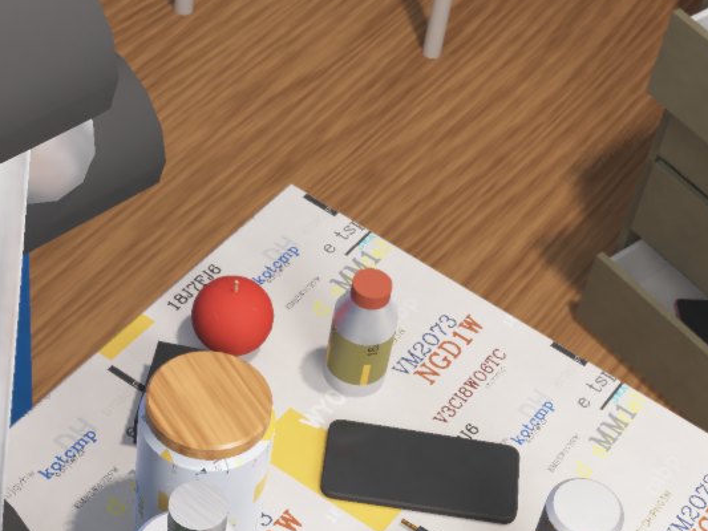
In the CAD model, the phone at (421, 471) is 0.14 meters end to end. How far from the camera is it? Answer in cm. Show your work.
Physical size ≈ 14.0 cm (given)
Opposite edges: (325, 457), (518, 485)
Apparent size = √((518 - 325)² + (485 - 457)²) = 195 px
Focal length ≈ 1680 px
Depth = focal length × physical size / apparent size = 1680 × 14.0 / 195 = 120.6 cm
